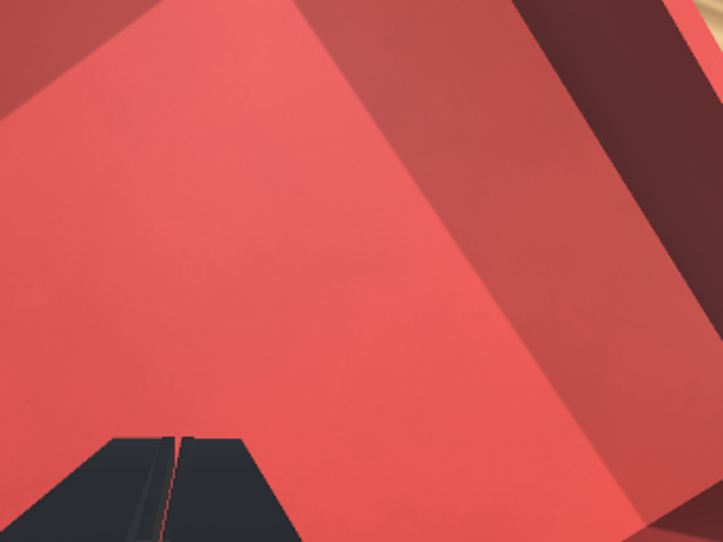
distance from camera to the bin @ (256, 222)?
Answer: Approximately 23.6 centimeters.
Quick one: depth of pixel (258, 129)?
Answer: Its depth is about 23 centimeters.
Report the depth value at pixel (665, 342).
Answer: About 25.7 centimeters from the camera.
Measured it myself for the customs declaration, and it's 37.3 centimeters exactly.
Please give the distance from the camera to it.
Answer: From what you told me, 37.3 centimeters.
